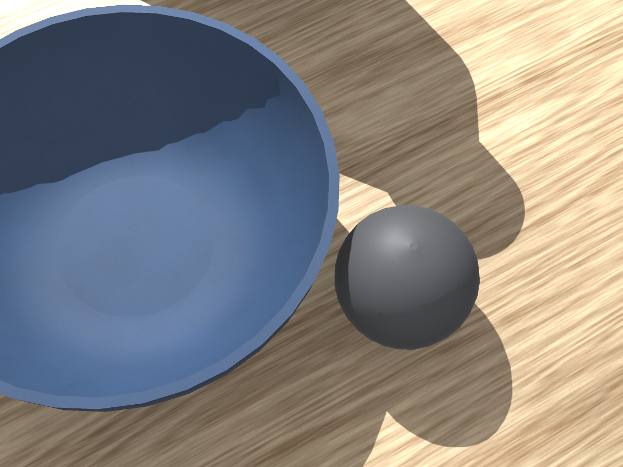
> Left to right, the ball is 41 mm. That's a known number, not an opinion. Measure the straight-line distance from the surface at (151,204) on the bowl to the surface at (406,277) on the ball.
In the real scene, the surface at (151,204) on the bowl and the surface at (406,277) on the ball are separated by 96 mm, point to point.
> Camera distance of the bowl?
In camera coordinates, the bowl has a depth of 293 mm.
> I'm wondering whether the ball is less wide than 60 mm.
yep
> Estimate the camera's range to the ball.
The ball has a depth from the camera of 241 mm.
